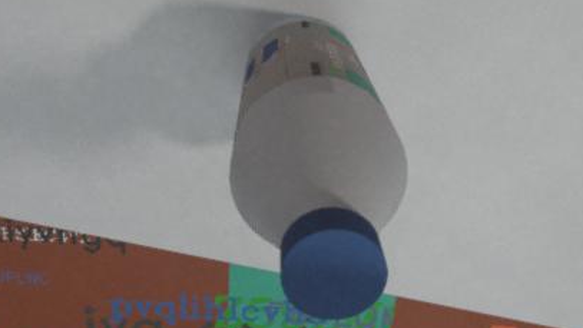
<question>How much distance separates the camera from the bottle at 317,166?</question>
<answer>0.194 m</answer>
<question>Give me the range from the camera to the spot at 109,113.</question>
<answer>0.371 m</answer>
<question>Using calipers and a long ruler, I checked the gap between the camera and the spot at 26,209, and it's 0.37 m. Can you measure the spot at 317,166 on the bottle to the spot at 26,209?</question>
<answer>0.255 m</answer>
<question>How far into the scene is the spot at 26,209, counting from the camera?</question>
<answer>0.37 m</answer>
